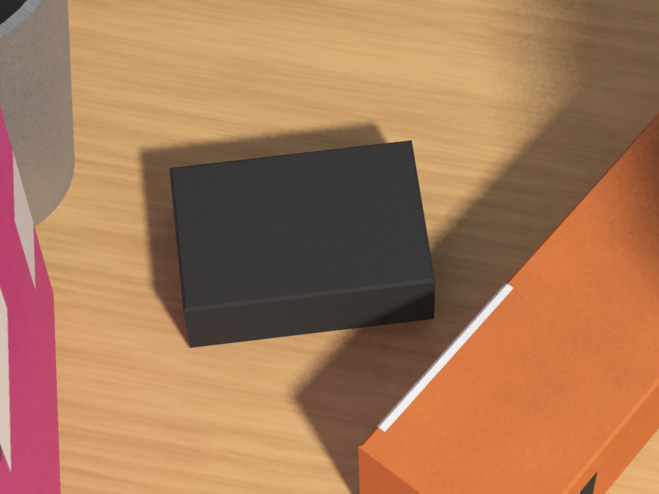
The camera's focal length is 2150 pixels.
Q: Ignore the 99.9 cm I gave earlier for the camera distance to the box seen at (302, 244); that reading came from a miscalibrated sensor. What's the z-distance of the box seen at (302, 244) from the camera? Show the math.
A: Physical span ≈ 6.4 cm
Endpoints: (178, 258), (426, 229)
Span in pixels = sqrt((426 - 178)^2 + (258 - 229)^2) = 250 px
Depth = focal length * physical span / span in pixels = 2150 * 6.4 / 250 = 55.0 cm
